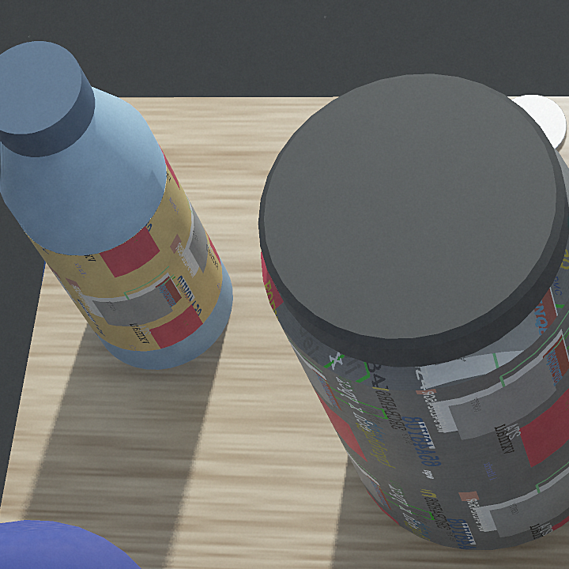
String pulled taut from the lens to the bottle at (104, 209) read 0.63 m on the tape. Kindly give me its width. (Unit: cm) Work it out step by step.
Distance = 63.0 cm, as given
Opposite edges: (36, 248), (166, 159)
Apparent size = √((166 - 36)² + (248 - 159)²) = 158 px
Focal length ≈ 2260 px
Physical size = distance × apparent size / focal length = 63.0 × 158 / 2260 = 4.4 cm
